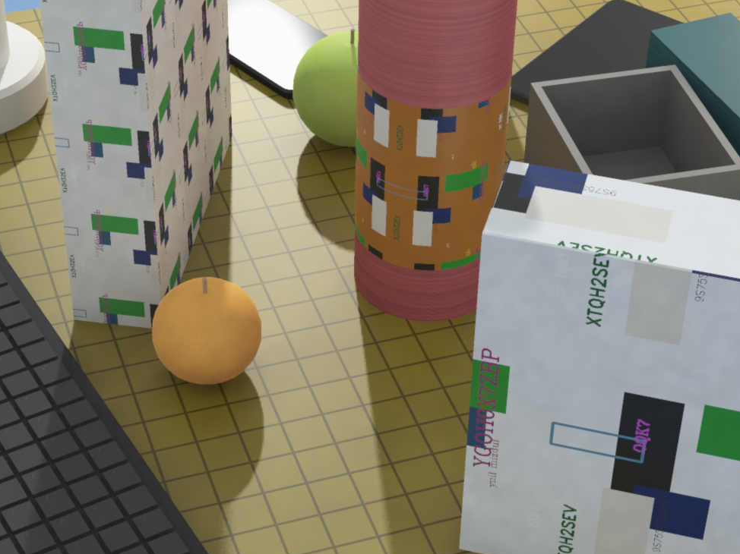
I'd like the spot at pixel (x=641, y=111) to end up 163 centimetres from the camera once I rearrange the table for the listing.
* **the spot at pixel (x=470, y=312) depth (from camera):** 112 centimetres.
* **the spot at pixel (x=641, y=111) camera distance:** 123 centimetres.
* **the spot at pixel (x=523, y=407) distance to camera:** 90 centimetres.
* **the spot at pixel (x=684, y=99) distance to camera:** 120 centimetres.
